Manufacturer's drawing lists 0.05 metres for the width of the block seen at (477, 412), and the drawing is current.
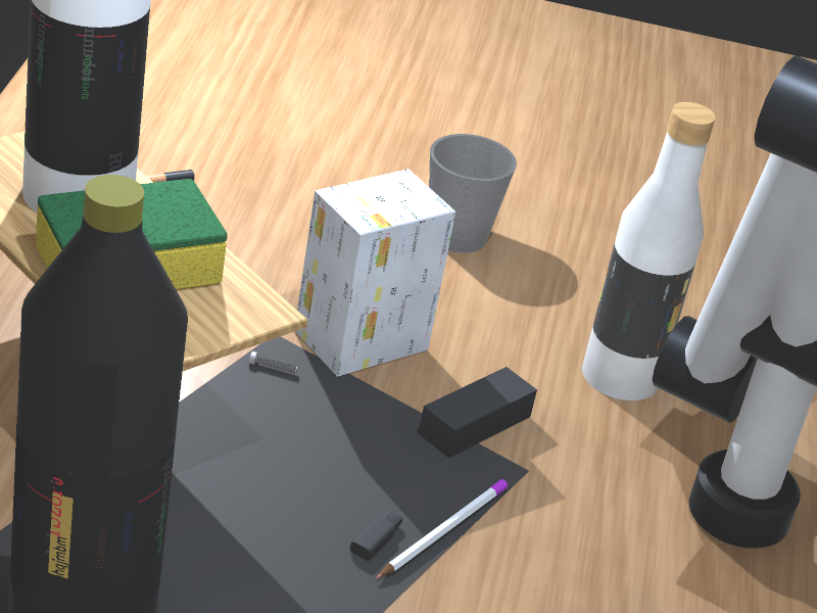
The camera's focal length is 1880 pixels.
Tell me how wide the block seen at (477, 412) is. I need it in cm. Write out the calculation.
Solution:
Physical span ≈ 5.0 cm (from the question)
There's nothing to calculate: the width is 5.0 cm.
